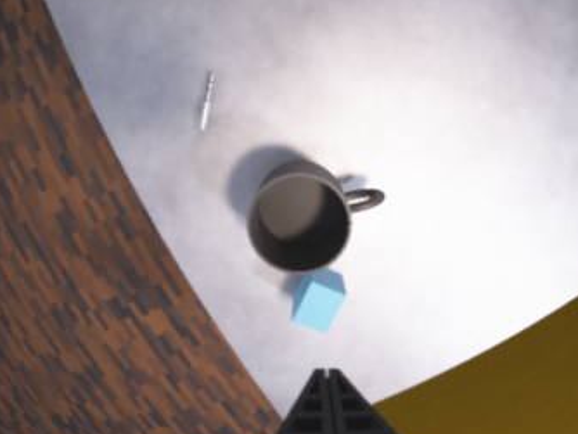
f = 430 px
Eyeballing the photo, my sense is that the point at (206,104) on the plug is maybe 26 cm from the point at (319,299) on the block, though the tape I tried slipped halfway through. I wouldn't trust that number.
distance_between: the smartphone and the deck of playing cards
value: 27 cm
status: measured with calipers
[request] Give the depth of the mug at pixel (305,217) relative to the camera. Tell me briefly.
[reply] 44.6 cm from the camera.
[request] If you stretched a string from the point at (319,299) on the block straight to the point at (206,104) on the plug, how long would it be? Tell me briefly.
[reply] Roughly 22.1 cm in a straight line.
